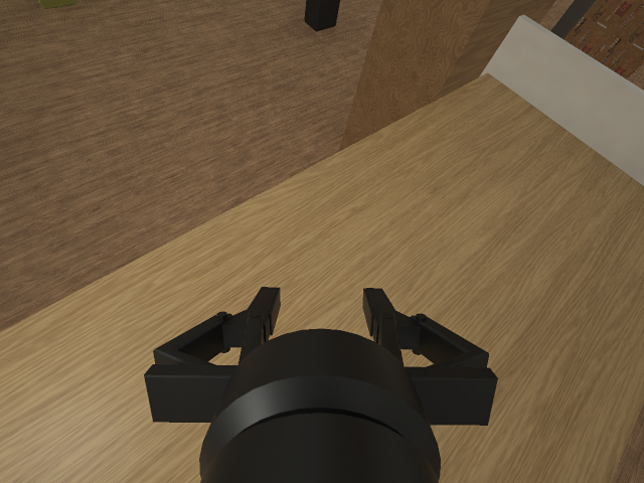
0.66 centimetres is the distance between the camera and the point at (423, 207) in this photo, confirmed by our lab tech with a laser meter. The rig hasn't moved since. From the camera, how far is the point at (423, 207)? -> 0.66 centimetres can't be right. It looks like about 45.6 centimetres.
